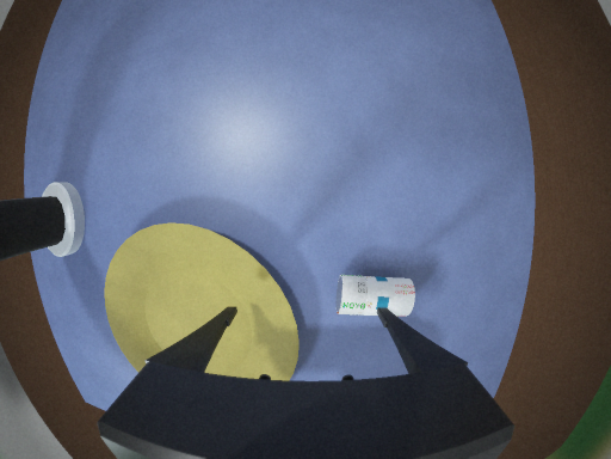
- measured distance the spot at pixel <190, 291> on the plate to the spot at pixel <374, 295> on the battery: 164 mm
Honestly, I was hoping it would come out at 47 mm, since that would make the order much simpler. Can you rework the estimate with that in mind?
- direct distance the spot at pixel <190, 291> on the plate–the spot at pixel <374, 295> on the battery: 164 mm
